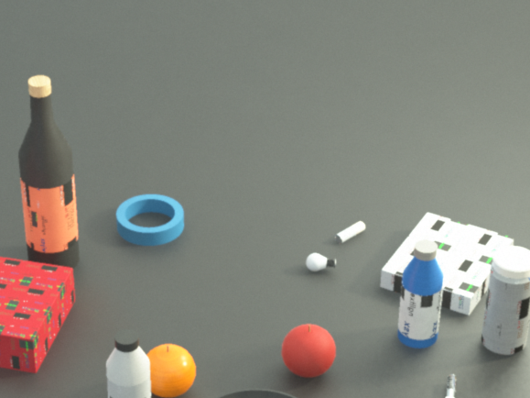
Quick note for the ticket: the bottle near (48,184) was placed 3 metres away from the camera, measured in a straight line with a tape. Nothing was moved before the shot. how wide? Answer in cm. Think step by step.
Distance from the camera = 300.0 cm (as stated)
Endpoints: (20, 174), (72, 170)
Span in pixels = √((72 - 20)² + (174 - 170)²) = 52 px
Focal length ≈ 1570 px
True span = distance from the camera × span in pixels / focal length = 300.0 × 52 / 1570 = 9.9 cm
